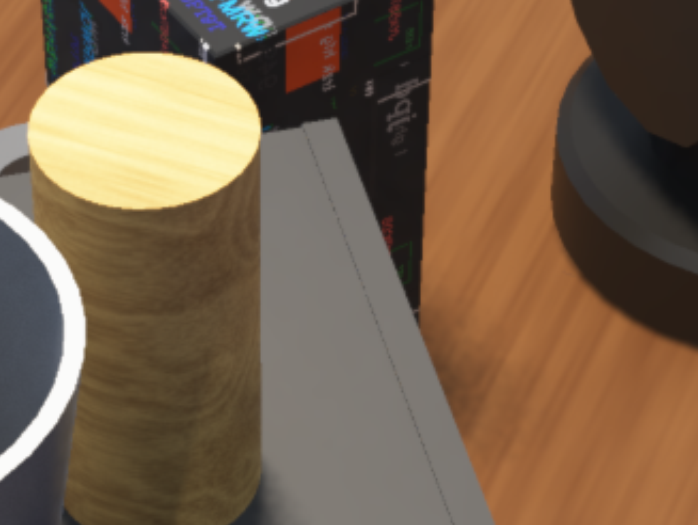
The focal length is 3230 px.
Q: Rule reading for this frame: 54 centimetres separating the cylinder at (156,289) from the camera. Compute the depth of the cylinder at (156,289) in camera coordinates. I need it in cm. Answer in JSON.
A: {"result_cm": 54}
